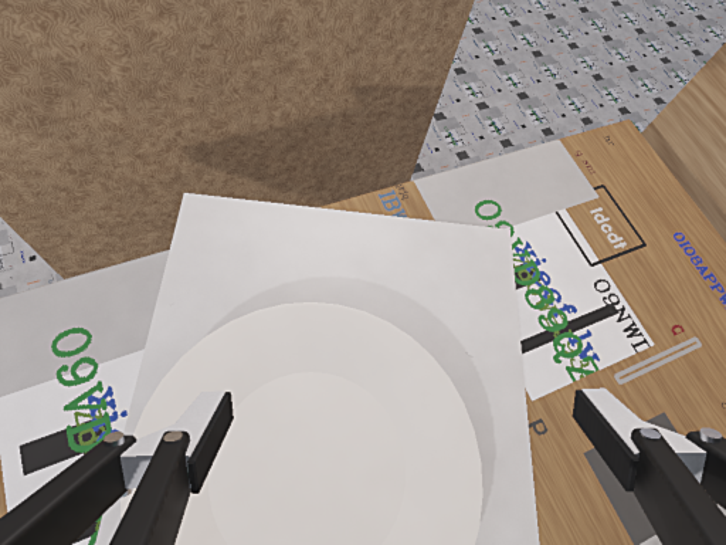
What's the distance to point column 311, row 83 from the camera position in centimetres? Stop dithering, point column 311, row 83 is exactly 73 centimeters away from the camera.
73 centimeters
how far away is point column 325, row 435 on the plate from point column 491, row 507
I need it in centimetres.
12.5 centimeters
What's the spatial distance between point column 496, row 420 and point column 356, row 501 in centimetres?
11.9 centimeters
